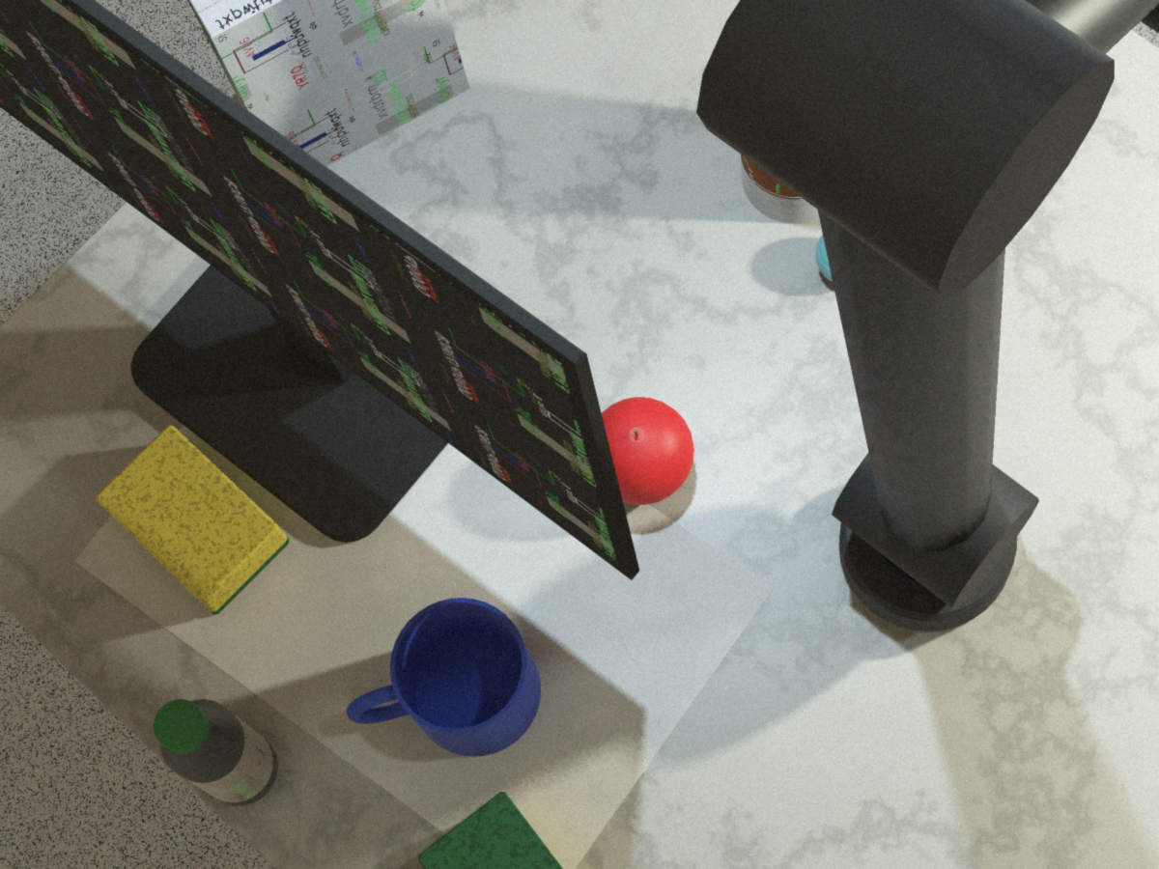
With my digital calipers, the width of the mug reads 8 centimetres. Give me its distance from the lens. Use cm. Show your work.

True size = 8.0 cm (your figure)
Edges: (391, 653), (539, 699)
Apparent size = sqrt((539 - 391)^2 + (699 - 653)^2) = 155 px
Focal length ≈ 2100 px
Depth = focal length * true size / apparent size = 2100 * 8.0 / 155 = 108.4 cm
